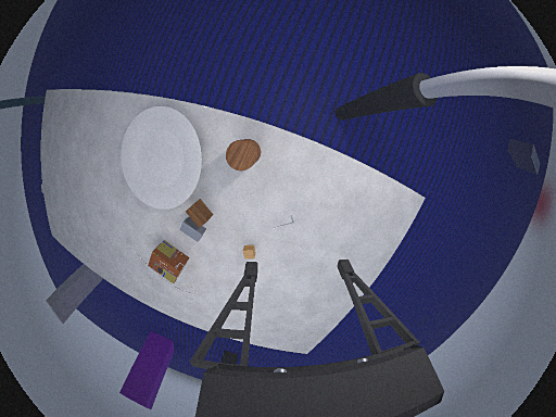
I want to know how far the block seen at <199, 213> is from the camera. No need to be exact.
43 centimetres

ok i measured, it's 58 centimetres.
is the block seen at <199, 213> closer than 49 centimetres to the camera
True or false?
false

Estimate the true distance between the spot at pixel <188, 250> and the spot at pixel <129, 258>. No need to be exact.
40 centimetres

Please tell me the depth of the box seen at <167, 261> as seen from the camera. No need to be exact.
63 centimetres

